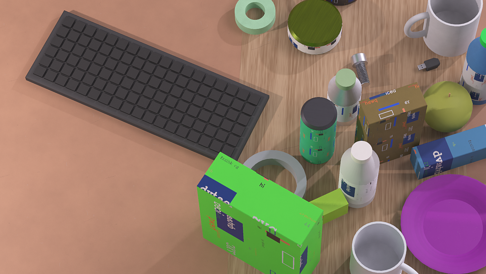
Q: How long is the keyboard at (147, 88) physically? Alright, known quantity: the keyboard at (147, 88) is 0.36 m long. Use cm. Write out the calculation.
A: Real size ≈ 36.0 cm (as stated)
Answer: 36.0 cm
